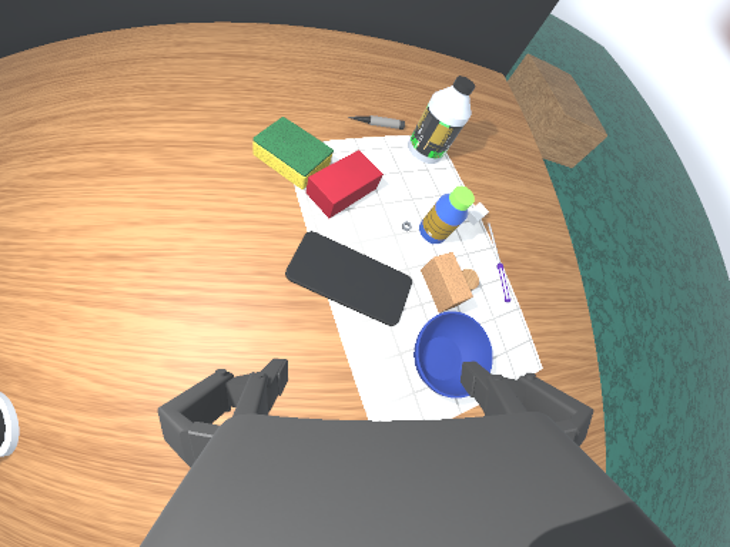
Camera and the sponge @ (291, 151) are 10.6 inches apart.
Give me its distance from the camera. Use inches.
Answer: 10.6 inches
